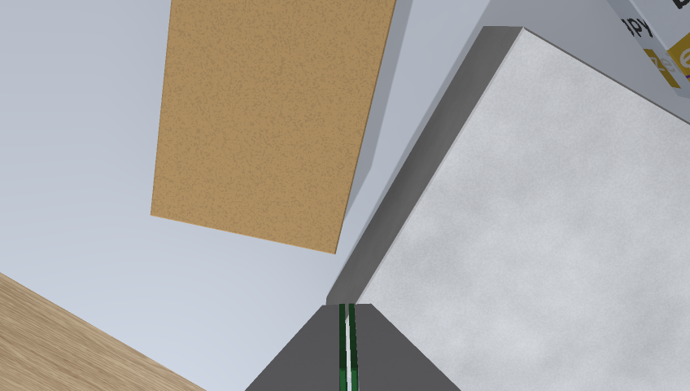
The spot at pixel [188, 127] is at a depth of 22.8 cm.
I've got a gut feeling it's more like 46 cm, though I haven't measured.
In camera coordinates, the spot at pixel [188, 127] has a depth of 22.8 cm.
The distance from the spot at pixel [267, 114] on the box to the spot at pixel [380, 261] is 8.4 cm.
